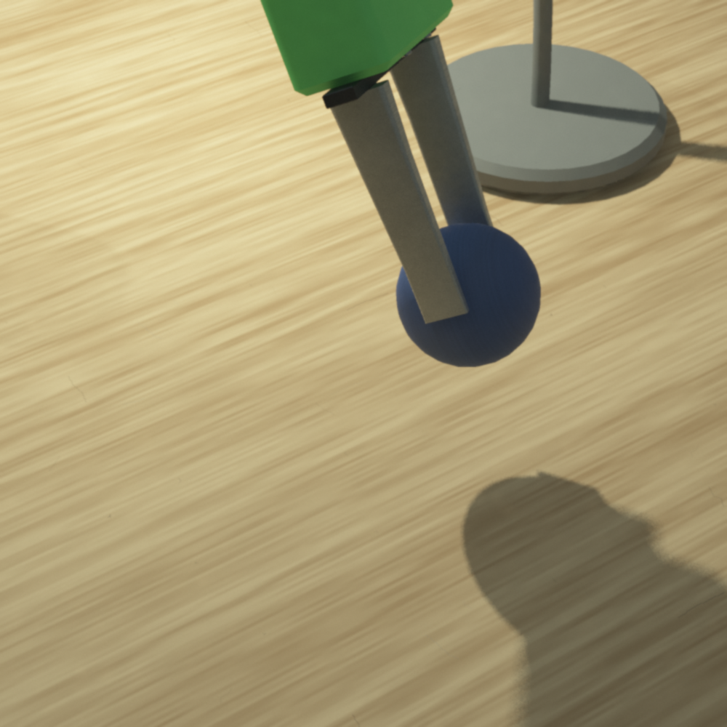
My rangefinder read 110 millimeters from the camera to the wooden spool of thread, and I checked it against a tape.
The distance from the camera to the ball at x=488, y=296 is 768 millimeters.
